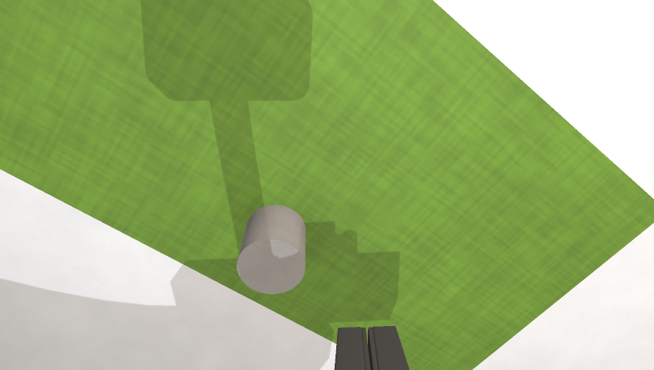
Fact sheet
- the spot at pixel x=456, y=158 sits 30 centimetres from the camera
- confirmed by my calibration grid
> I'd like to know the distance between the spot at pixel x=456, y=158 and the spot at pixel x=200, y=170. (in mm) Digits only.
183
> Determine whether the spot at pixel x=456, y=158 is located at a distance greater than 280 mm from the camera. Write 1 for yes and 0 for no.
1
